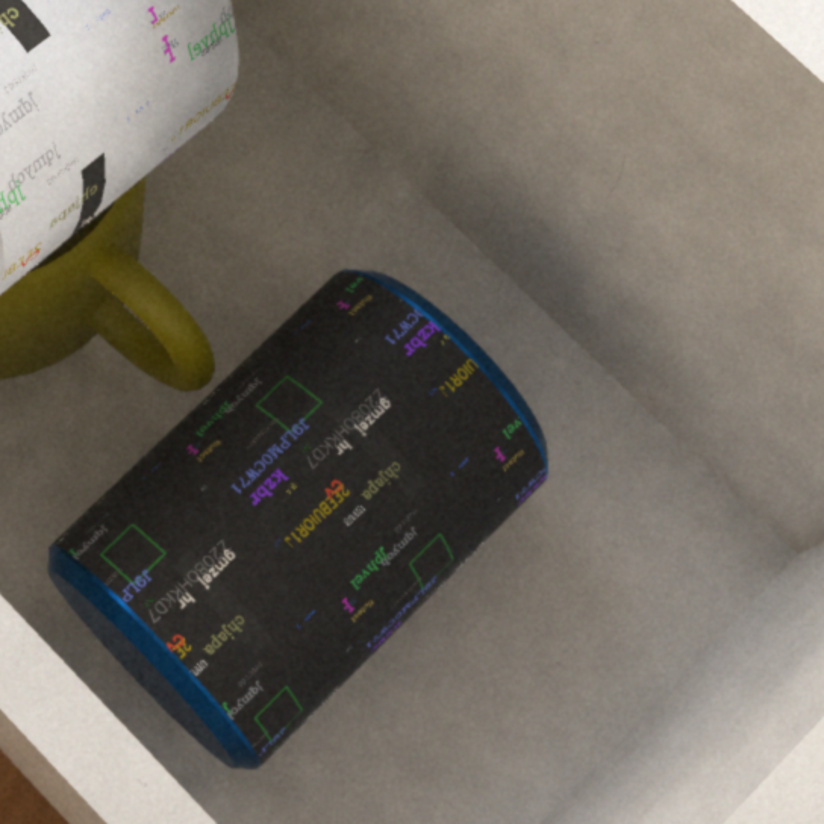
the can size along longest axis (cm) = 11.7
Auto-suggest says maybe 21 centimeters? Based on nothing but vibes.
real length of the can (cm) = 11.7
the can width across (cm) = 7.2
